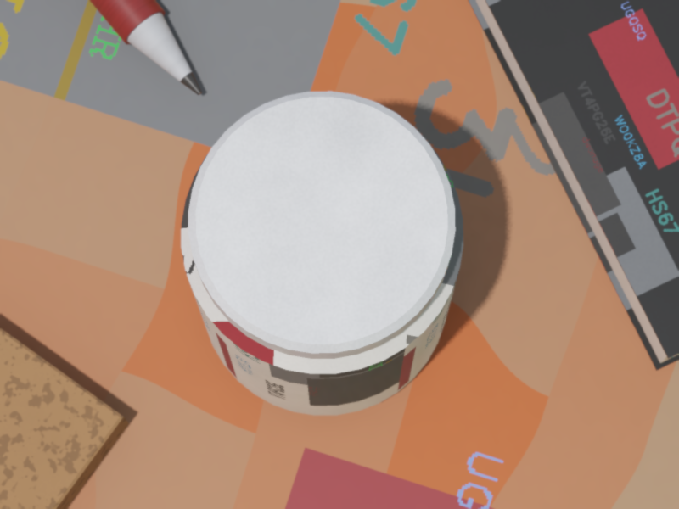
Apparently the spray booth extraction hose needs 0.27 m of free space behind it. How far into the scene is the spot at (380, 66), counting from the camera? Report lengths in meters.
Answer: 0.786
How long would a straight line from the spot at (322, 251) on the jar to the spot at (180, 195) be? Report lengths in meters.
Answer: 0.138
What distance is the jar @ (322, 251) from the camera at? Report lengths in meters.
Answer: 0.649
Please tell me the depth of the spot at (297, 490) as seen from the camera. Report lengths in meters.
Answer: 0.762
